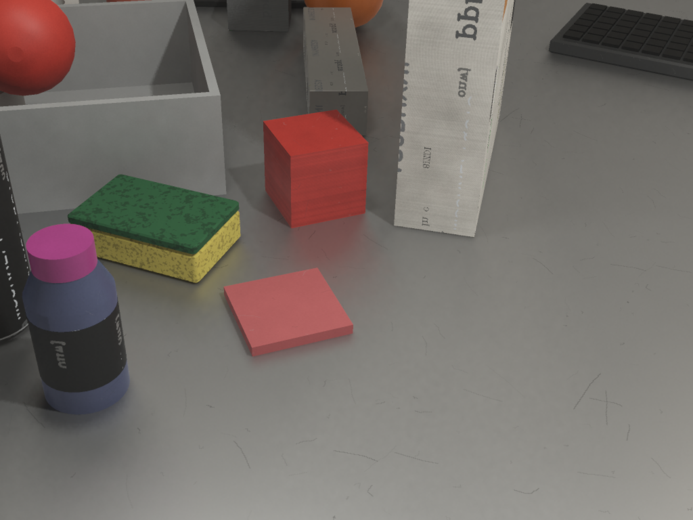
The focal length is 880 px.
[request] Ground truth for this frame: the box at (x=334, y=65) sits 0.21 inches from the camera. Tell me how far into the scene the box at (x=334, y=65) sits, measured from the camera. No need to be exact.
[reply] That 0.21 inches doesn't fit this picture. I'd estimate 28 inches.
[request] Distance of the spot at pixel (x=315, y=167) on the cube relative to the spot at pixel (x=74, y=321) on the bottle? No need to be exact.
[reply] 8 inches.
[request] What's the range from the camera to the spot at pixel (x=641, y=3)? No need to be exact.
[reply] 39 inches.
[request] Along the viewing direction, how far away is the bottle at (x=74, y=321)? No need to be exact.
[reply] 16 inches.
